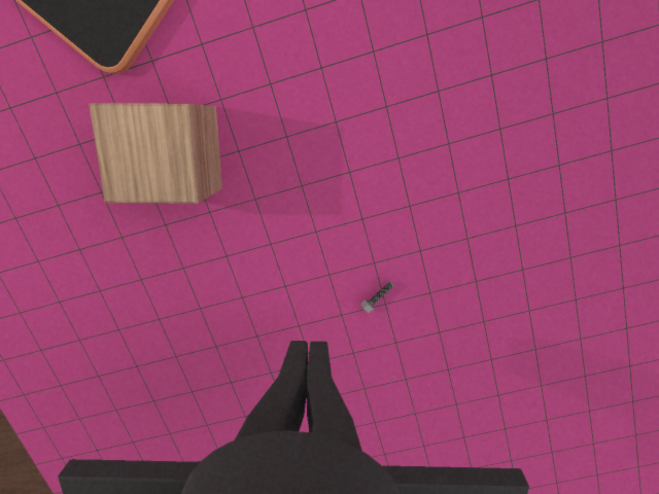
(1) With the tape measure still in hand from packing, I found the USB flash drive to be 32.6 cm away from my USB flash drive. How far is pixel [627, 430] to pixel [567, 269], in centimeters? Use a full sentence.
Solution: The segment joining pixel [627, 430] and pixel [567, 269] has a length of 11.6 cm.
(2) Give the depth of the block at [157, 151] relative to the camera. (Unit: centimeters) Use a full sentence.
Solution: Measured from the camera, the block at [157, 151] is 16.5 cm away.
